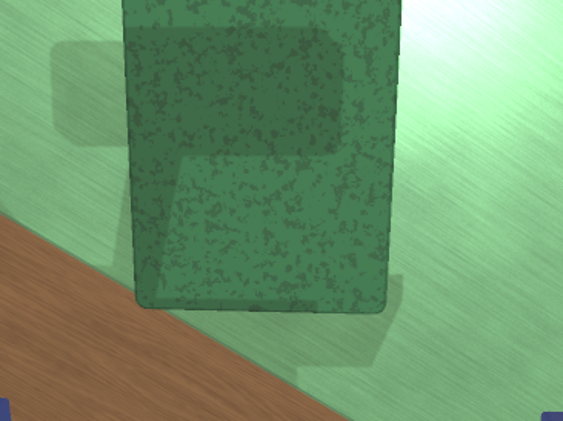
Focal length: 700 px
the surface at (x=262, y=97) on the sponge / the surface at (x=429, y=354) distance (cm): 11.1
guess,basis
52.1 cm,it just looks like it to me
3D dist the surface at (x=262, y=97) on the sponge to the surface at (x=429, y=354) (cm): 11.1
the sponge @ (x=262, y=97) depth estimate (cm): 17.5
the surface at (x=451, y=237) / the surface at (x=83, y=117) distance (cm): 12.2
